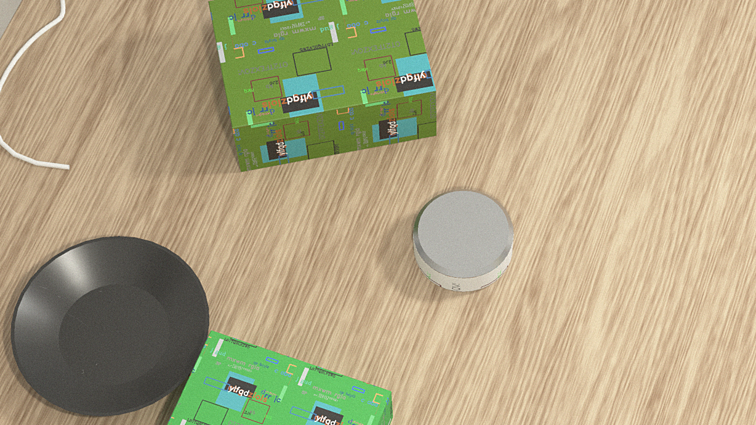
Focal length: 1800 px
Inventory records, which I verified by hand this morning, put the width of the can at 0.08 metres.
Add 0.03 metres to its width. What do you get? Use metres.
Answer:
0.11 metres
